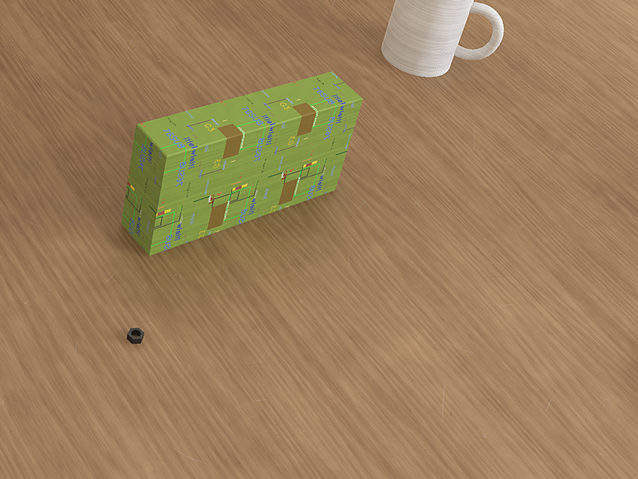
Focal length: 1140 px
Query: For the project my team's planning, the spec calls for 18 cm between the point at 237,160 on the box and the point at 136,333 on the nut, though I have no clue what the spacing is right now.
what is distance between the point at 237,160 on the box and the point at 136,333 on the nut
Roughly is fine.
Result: 14 cm
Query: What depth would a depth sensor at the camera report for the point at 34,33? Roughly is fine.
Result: 97 cm
